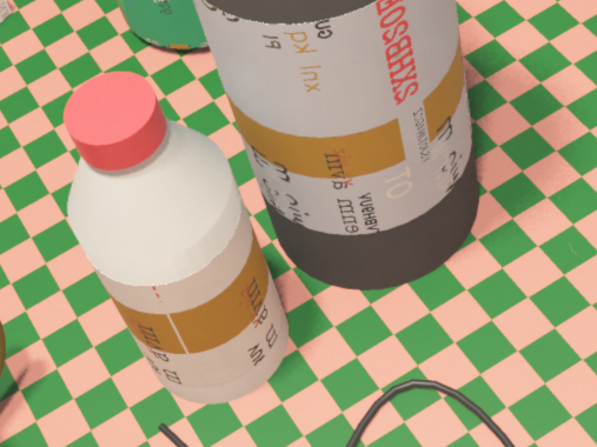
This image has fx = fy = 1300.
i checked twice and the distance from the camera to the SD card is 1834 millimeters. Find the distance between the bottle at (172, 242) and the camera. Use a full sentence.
In camera coordinates, the bottle at (172, 242) has a depth of 426 millimeters.

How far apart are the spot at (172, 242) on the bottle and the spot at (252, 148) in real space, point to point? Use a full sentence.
Measured in 3D, the distance from the spot at (172, 242) on the bottle to the spot at (252, 148) is 69 millimeters.

